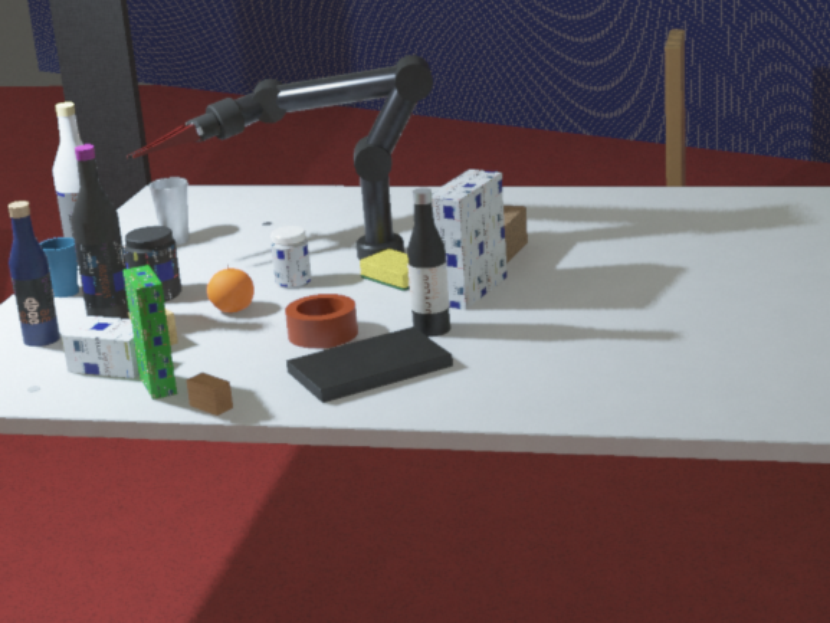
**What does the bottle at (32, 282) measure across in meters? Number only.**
0.06

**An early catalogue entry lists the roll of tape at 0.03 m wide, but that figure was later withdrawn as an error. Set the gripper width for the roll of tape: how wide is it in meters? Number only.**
0.11

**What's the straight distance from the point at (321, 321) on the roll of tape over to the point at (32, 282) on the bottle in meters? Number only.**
0.47

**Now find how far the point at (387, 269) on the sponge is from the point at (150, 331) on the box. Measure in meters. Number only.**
0.52

